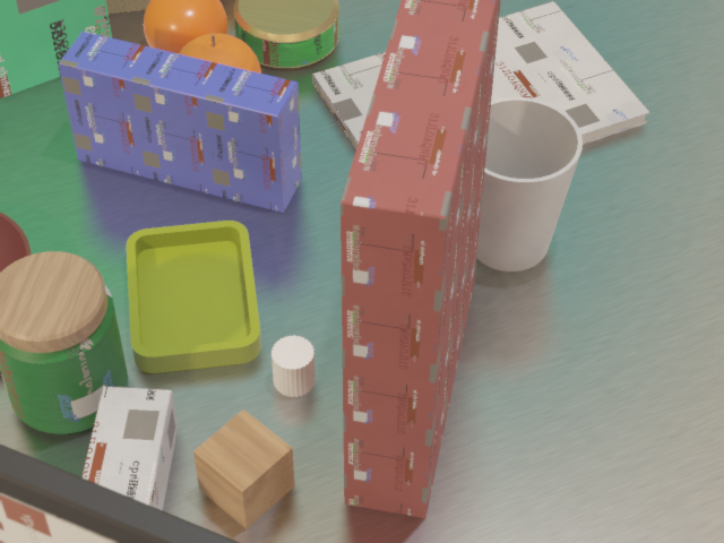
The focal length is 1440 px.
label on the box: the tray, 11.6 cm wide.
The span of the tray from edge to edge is 11.6 cm.
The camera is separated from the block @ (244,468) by 116.2 cm.
